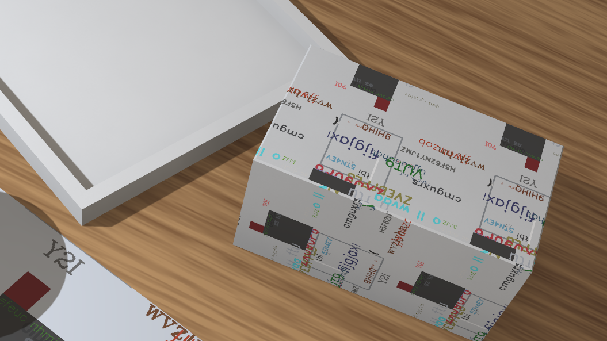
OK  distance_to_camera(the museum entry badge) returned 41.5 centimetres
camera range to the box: 43.1 centimetres
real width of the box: 12.6 centimetres
